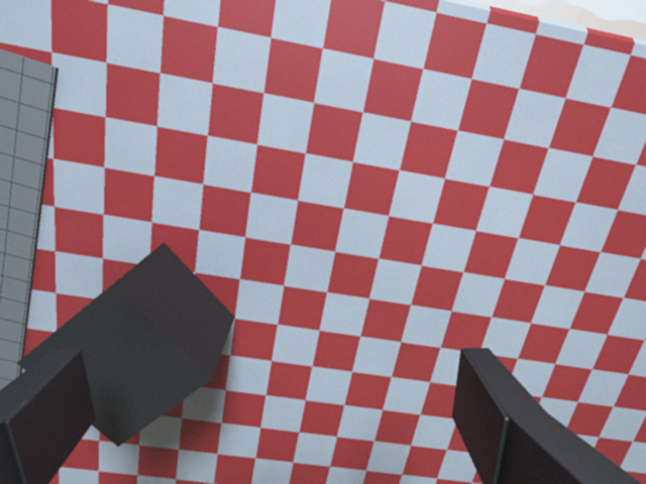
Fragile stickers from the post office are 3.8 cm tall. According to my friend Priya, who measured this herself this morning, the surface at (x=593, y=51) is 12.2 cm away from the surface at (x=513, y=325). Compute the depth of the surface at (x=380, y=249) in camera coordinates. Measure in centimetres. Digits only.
17.6
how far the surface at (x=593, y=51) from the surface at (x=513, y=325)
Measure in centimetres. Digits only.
12.2
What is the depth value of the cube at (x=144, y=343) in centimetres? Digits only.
13.3
